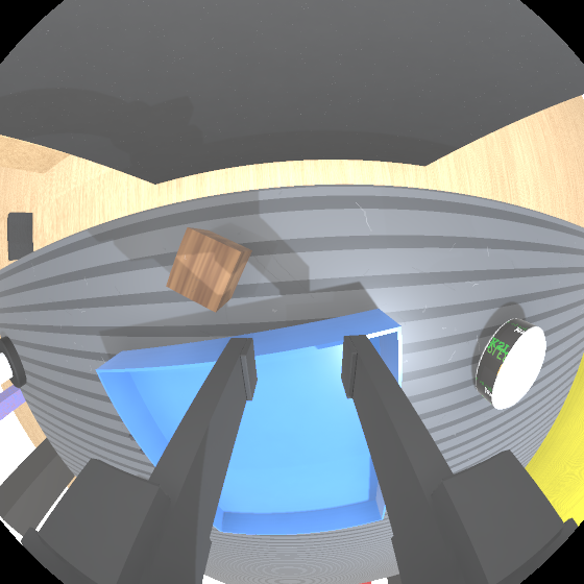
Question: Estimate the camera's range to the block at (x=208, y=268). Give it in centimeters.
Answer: ~10.8 centimetres

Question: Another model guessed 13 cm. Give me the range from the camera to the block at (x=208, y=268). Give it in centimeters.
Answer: ~10.8 centimetres

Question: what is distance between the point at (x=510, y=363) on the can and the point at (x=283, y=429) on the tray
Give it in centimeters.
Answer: ~19.5 centimetres

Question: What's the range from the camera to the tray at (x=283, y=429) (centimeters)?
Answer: ~16.3 centimetres

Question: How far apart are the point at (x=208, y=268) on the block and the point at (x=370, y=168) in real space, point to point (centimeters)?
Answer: ~87.1 centimetres

